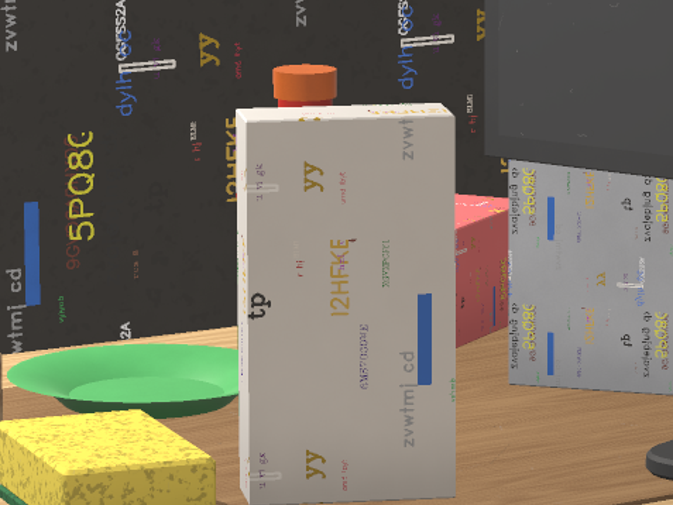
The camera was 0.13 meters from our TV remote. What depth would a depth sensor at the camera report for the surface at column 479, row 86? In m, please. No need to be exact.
3.1 meters or so.

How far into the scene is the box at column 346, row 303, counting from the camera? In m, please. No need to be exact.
About 2.3 meters from the camera.

